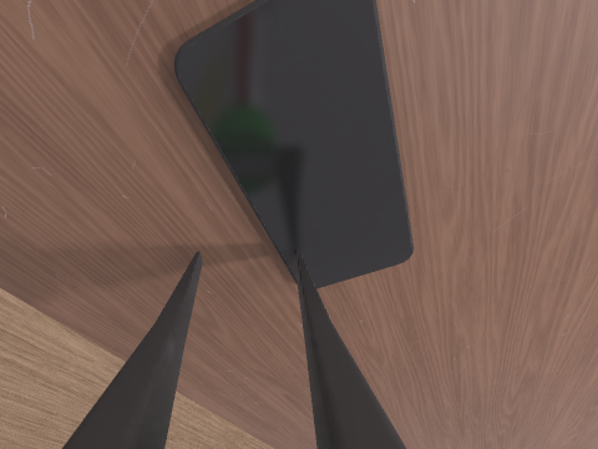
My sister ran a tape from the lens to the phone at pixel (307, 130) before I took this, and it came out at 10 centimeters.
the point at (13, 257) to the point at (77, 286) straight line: 3.2 centimeters
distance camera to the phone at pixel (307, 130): 10 centimeters
